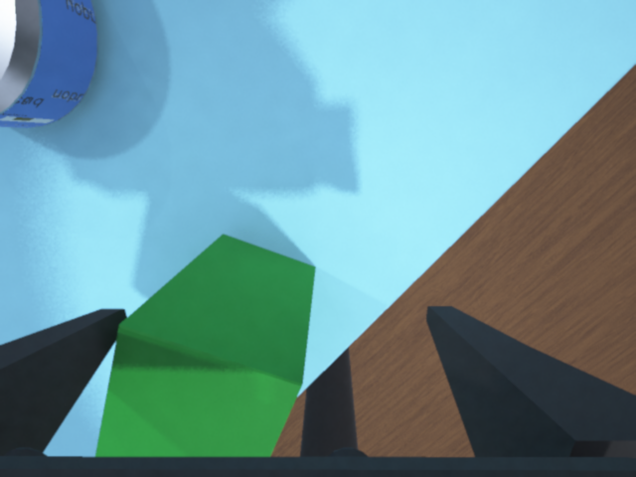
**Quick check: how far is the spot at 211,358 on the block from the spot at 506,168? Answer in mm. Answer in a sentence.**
A string stretched from the spot at 211,358 on the block to the spot at 506,168 would measure 144 mm.

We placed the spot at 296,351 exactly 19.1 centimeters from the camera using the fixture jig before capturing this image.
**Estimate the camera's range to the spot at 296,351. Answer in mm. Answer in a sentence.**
The z-distance from the camera to the spot at 296,351 is 191 mm.

